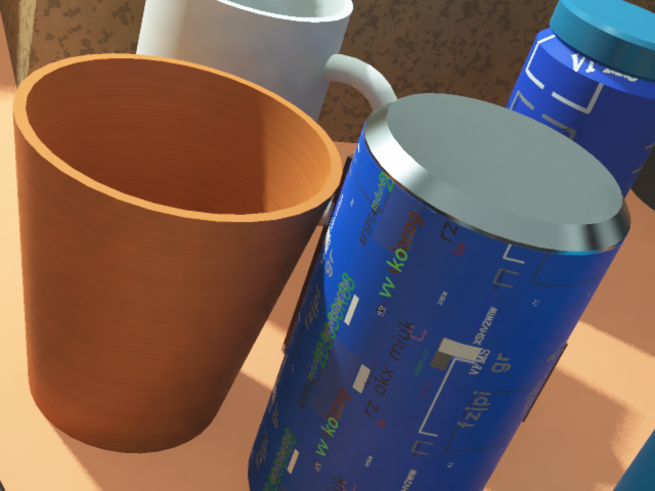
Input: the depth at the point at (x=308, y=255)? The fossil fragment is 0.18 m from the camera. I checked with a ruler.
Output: about 0.375 m
